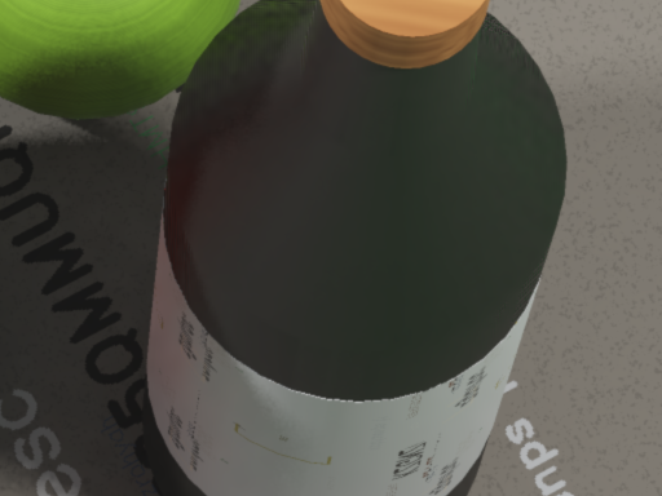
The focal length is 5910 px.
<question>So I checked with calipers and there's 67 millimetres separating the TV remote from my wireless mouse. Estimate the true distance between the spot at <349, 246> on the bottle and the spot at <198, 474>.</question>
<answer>165 millimetres</answer>
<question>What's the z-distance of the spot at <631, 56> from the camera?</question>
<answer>1331 millimetres</answer>
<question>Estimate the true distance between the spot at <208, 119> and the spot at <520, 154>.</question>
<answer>59 millimetres</answer>
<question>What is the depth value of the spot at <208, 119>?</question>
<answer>1108 millimetres</answer>
